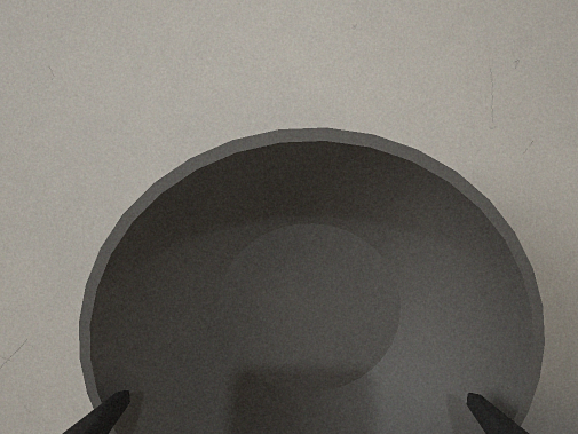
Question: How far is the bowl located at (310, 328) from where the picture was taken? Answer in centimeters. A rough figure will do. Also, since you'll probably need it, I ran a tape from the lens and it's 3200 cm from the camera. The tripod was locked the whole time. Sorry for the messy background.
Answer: I think there's been a mix-up: it looks like 13 cm, not 3200 cm.

